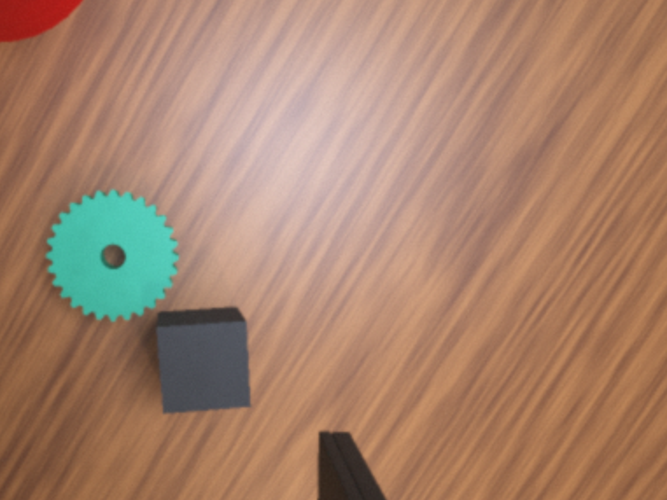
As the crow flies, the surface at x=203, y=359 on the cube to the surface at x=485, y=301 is 12.7 centimeters.
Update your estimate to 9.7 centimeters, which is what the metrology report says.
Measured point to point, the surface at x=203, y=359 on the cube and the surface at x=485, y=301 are 9.7 centimeters apart.
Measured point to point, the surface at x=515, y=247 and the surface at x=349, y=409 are 7.5 centimeters apart.
